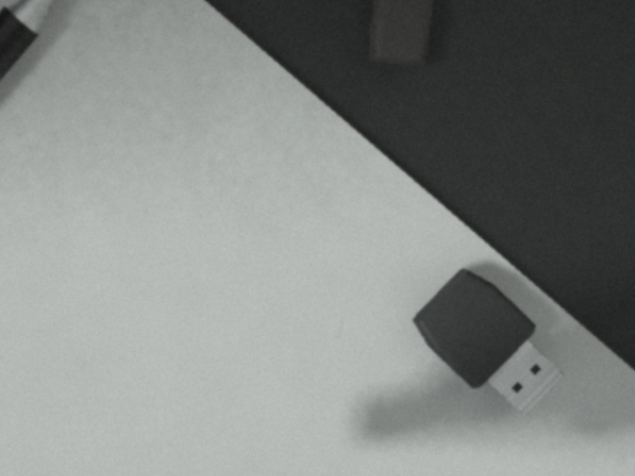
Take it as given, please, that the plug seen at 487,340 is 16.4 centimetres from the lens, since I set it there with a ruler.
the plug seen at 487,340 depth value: 16.4 centimetres
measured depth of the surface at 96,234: 16.9 centimetres
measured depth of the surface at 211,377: 17.1 centimetres
